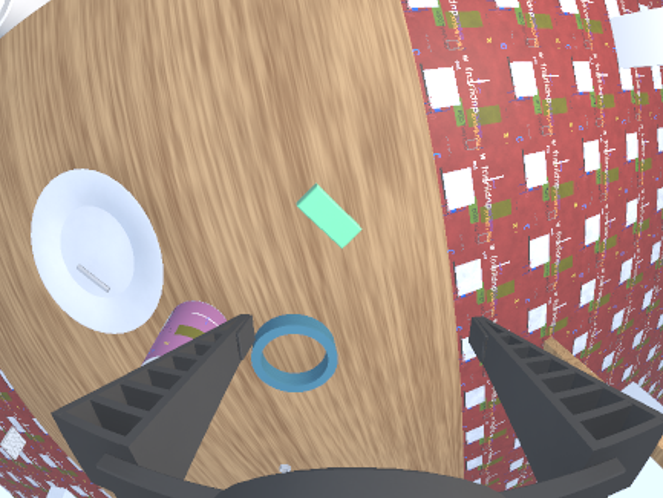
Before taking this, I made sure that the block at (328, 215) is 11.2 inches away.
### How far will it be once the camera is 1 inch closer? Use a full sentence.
That comes to 10.2 inches.

